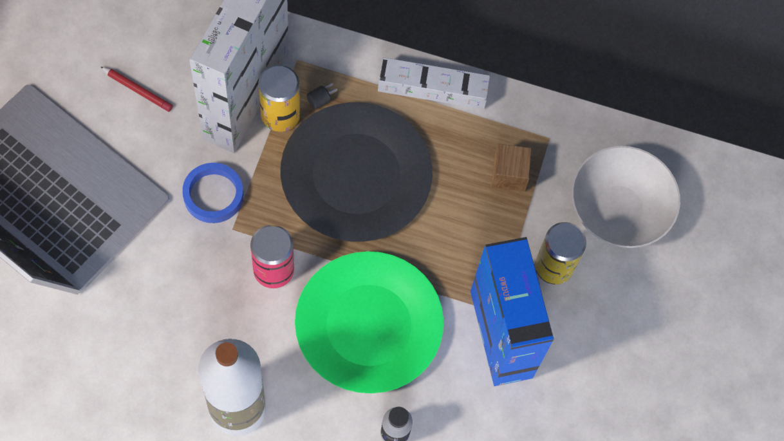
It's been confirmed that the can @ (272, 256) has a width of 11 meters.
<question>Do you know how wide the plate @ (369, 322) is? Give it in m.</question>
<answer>0.24 meters.</answer>
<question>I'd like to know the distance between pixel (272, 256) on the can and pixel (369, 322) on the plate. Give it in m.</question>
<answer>0.2 meters.</answer>
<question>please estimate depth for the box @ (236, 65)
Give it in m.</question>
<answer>2.19 meters.</answer>
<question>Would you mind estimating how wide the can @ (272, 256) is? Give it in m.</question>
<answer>11 meters can't be right. It looks like about 0.06 meters.</answer>
